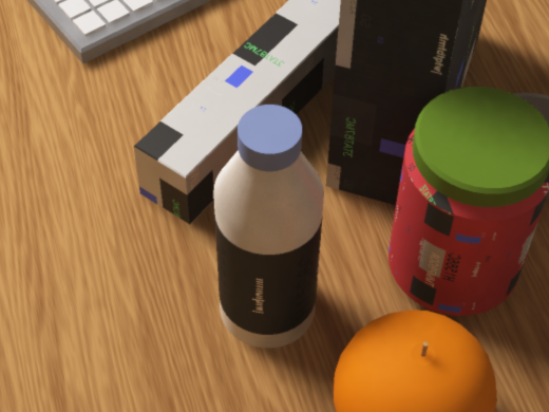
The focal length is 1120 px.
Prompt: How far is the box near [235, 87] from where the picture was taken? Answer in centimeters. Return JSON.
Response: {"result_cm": 68.4}

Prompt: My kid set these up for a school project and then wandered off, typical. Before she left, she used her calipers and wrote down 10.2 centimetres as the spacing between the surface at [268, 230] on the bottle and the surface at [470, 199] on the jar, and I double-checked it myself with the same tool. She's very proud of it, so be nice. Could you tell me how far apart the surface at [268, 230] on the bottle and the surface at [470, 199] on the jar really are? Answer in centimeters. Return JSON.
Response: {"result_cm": 10.2}

